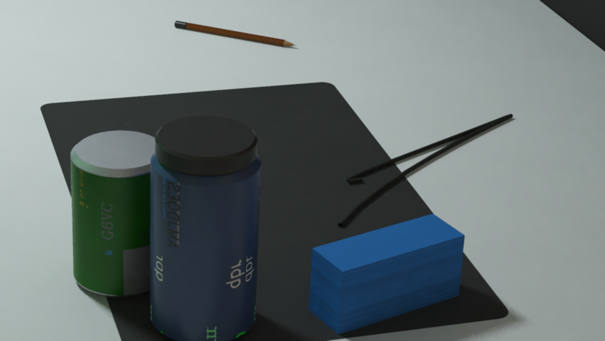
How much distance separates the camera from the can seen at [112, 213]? 113.9cm
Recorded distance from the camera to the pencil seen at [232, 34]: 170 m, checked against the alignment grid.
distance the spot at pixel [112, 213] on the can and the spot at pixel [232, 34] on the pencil 55.4cm
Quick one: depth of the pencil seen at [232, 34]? About 166cm, going by the photo. Is 170 m a typo?
